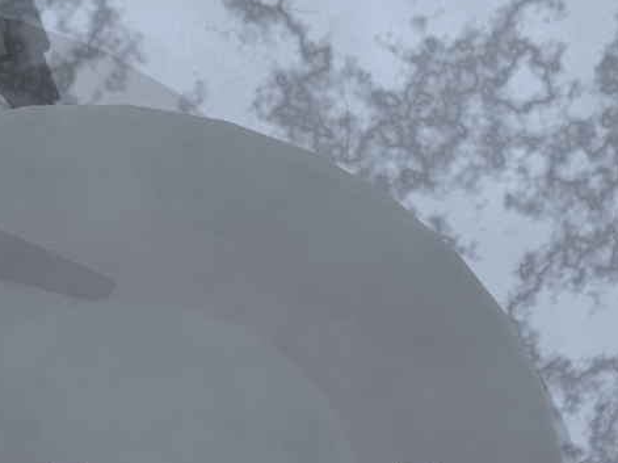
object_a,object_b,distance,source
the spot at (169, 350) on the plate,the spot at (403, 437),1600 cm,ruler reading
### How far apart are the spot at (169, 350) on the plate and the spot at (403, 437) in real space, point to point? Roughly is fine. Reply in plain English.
Roughly 7 cm. The 1600 cm figure must have the wrong number or unit.

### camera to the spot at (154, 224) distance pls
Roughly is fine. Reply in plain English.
Its depth is about 13 cm.

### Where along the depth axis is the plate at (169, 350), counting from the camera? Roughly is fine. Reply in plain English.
Its depth is about 15 cm.

